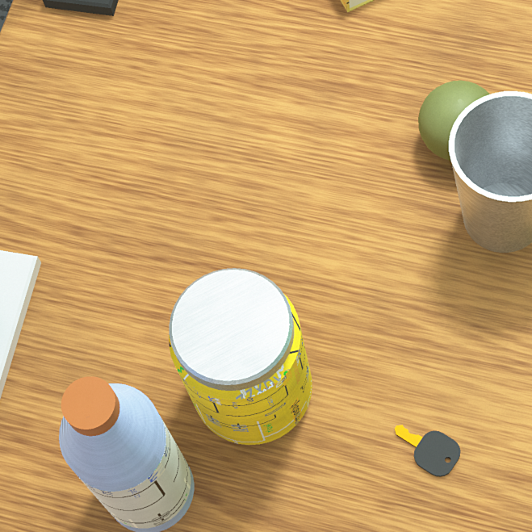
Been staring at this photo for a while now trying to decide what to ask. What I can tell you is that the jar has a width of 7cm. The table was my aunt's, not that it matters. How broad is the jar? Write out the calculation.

True size = 7.0 cm (given)
No estimate is needed, so the answer is 7.0 cm.
